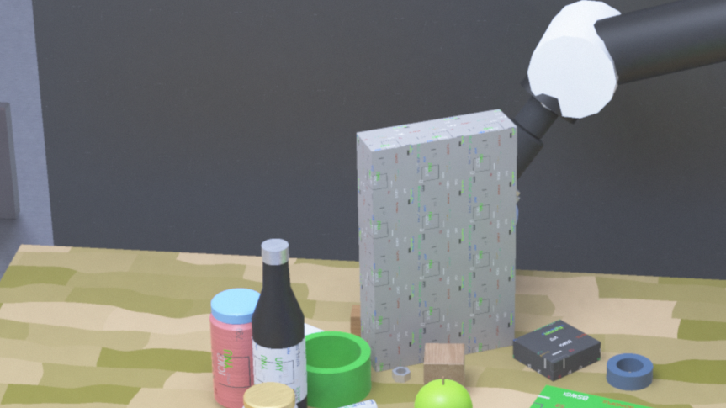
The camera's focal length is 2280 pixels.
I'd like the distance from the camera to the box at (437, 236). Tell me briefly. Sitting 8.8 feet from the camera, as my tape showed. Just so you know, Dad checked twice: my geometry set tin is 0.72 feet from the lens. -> The box at (437, 236) is at a depth of 8.8 feet.
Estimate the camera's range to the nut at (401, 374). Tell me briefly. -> The nut at (401, 374) sits 8.9 feet from the camera.
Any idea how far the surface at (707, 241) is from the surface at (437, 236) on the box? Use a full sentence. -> Going straight from the surface at (437, 236) on the box to the surface at (707, 241) covers 1.9 feet.
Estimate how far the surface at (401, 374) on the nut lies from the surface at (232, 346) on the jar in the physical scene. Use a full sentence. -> The distance from the surface at (232, 346) on the jar to the surface at (401, 374) on the nut is 0.7 feet.
